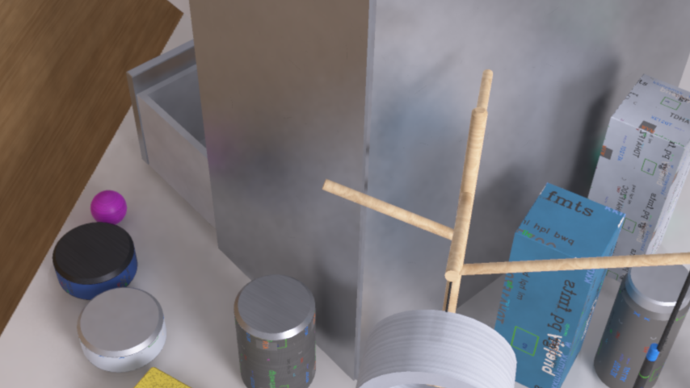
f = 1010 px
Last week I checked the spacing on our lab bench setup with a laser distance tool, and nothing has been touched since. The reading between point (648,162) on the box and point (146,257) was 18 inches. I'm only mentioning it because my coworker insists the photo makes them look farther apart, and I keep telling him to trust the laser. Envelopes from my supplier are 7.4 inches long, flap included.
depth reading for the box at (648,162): 32.7 inches
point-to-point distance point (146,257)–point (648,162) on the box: 18 inches
